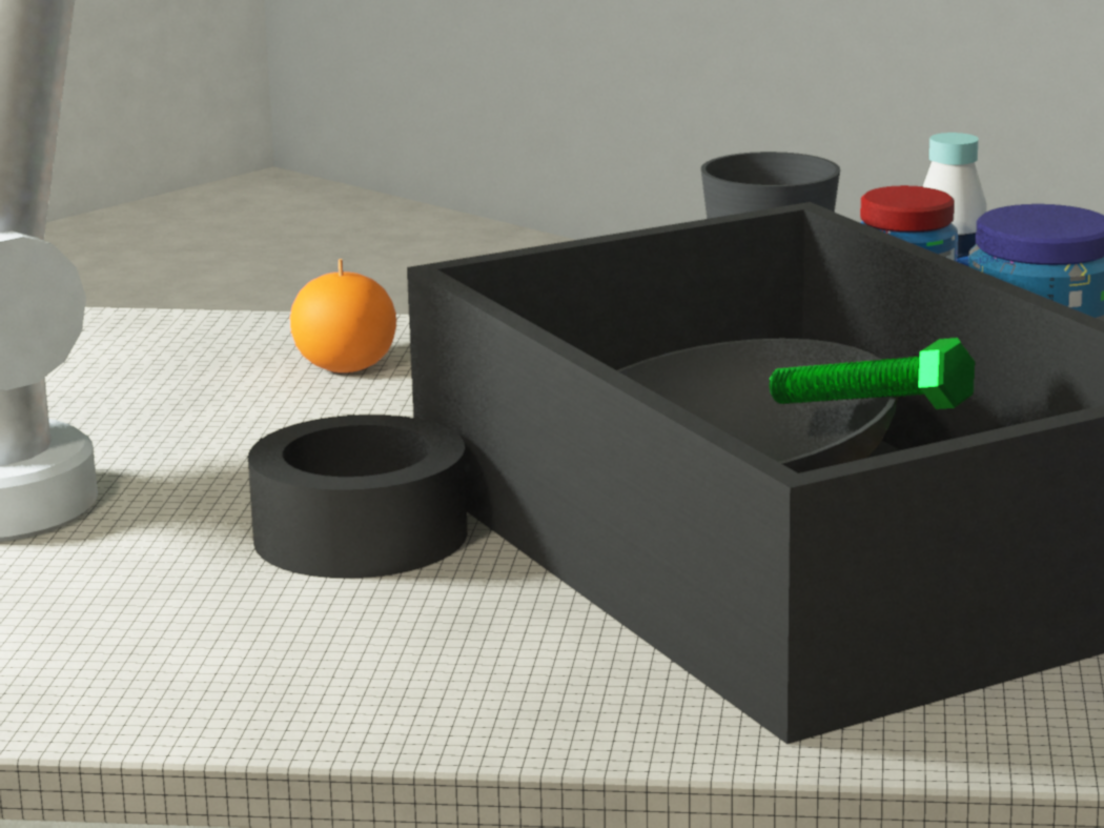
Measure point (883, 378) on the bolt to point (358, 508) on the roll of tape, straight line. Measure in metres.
0.28m
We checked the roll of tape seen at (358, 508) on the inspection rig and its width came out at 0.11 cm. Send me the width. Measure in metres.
0.11 cm can't be right. It looks like about 0.11m.
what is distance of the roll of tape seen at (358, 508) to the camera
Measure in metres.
1.26m
